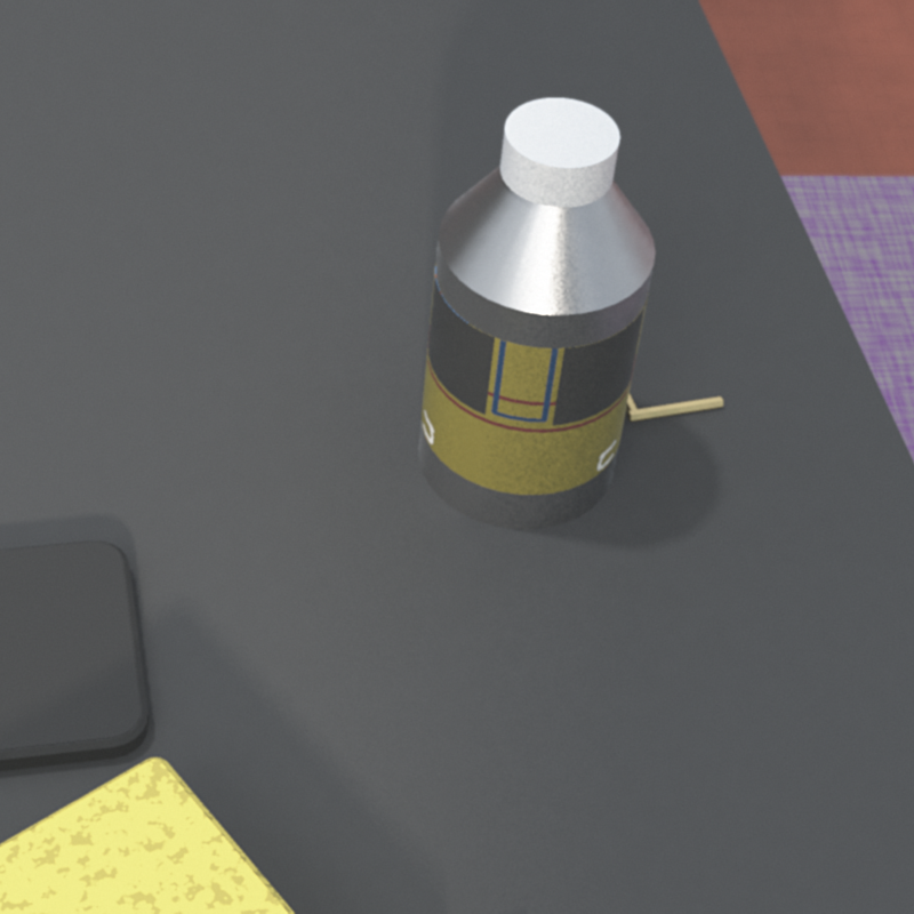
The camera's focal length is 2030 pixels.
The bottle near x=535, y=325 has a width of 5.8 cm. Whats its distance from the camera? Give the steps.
Physical size ≈ 5.8 cm (given)
Edge pixels: (432, 297), (640, 329)
Size in the image = √((640 − 432)² + (329 − 297)²) = 210 px
Distance from the camera = focal length × physical size ÷ size in the image = 2030 × 5.8 ÷ 210 = 56.1 cm
